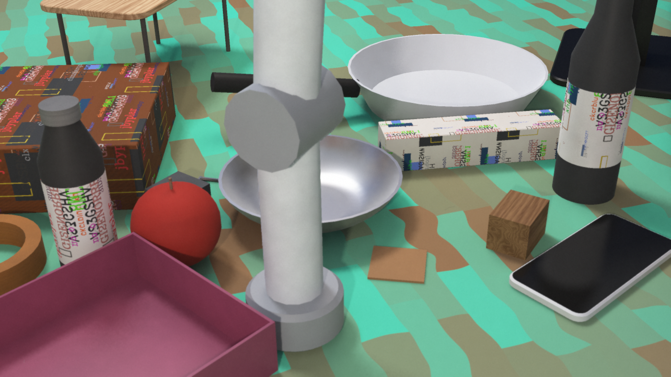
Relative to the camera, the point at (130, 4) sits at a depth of 0.904 m.
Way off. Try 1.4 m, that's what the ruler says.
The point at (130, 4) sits 1.4 m from the camera.
